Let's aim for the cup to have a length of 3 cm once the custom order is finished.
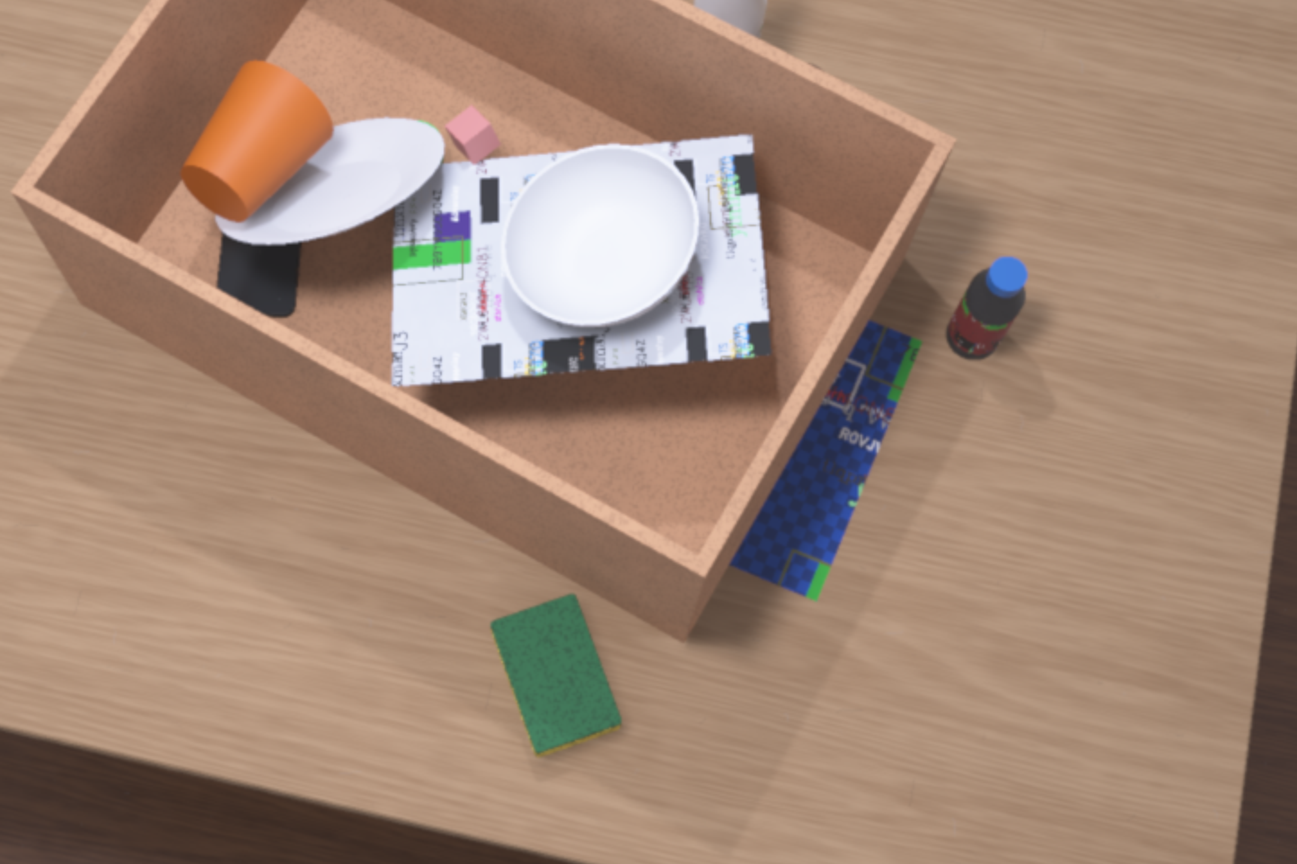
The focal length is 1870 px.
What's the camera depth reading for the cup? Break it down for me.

True span ≈ 12.5 cm
Edges: (193, 195), (304, 84)
Span in pixels = sqrt((304 - 193)^2 + (195 - 84)^2) = 157 px
Distance from the camera = focal length * true span / span in pixels = 1870 * 12.5 / 157 = 148.9 cm
